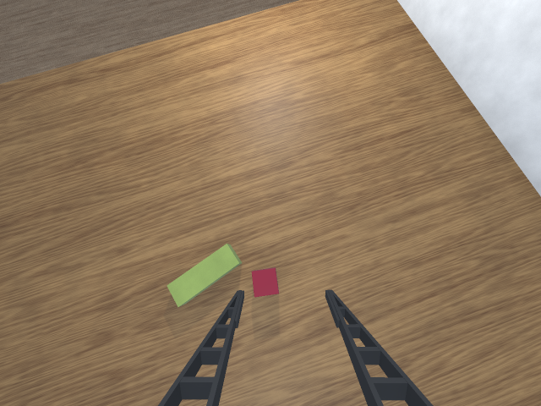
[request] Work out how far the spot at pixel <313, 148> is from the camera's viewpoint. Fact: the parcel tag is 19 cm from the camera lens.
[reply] 37 cm
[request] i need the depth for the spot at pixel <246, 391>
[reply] 28 cm
